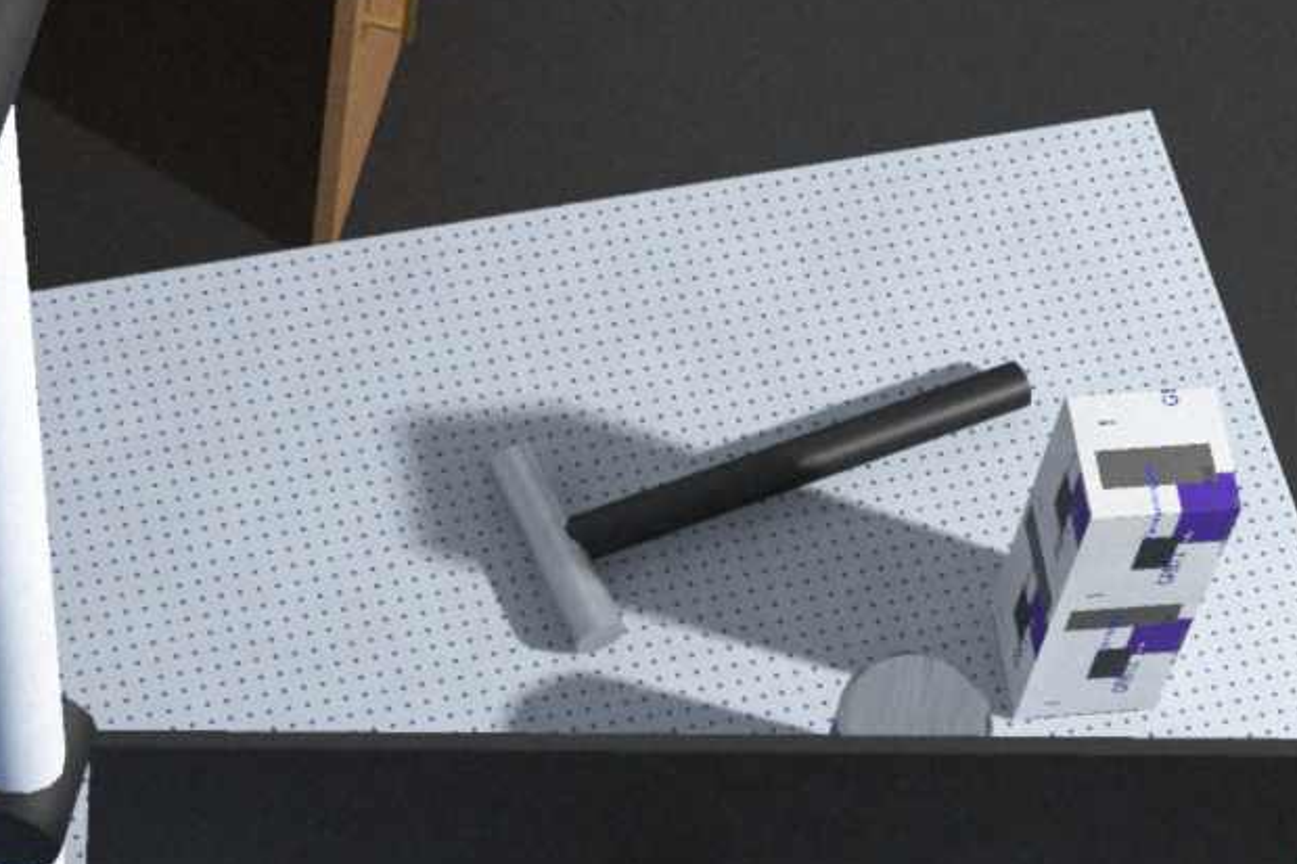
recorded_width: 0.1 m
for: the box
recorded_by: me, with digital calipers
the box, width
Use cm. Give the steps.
Physical size = 10.0 cm, as given
Answer: 10.0 cm
